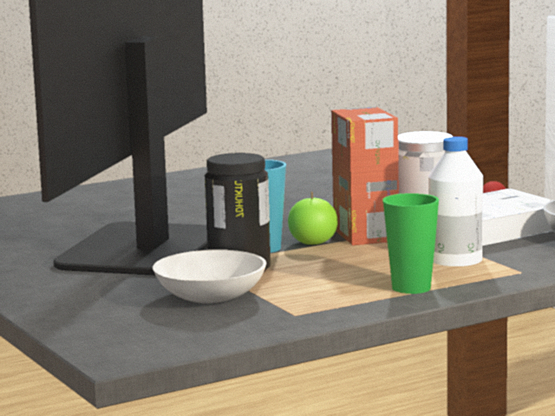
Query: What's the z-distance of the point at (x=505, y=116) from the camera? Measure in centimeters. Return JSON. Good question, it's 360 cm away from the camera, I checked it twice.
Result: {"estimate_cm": 360}
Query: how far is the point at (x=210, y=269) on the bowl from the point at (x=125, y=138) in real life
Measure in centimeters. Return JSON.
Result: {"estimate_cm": 22}
